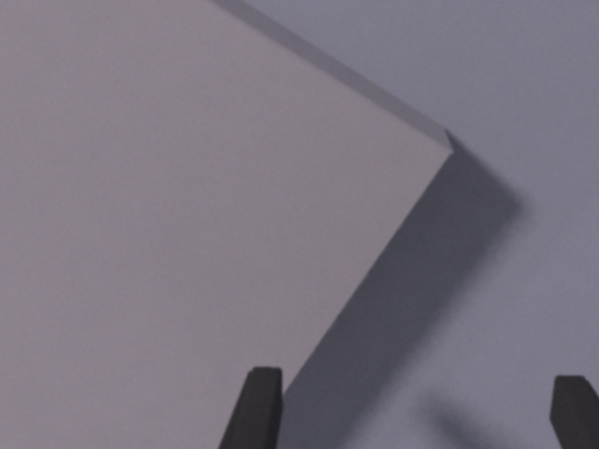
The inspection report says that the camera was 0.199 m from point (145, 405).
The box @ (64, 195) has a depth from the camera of 0.179 m.
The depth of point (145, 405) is 0.199 m.
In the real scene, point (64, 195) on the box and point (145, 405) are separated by 0.065 m, point to point.
